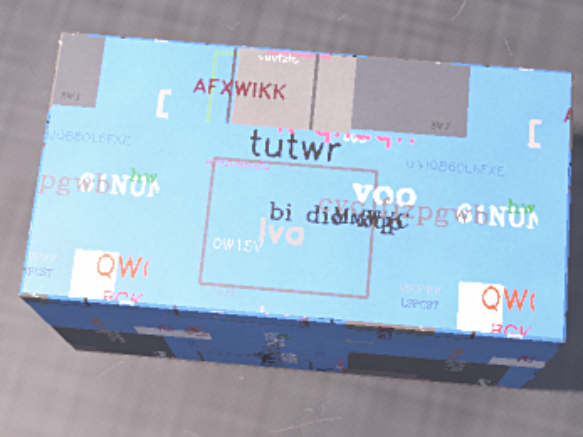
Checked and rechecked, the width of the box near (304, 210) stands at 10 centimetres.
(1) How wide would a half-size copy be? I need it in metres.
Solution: It works out to 0.05 m.
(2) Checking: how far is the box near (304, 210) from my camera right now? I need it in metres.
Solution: It's 0.261 m away.
